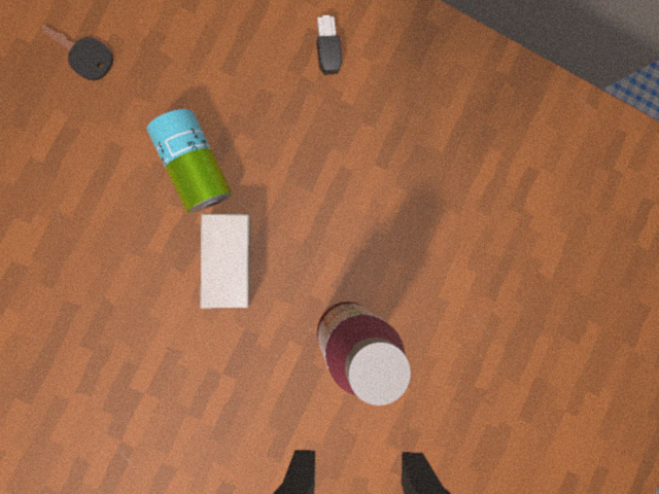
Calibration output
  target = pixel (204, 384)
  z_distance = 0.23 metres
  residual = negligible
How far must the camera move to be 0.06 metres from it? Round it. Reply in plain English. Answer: It works out to 0.17 metres.
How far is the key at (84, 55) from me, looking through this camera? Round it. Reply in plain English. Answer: The camera sees the key at (84, 55) at a depth of 0.22 metres.
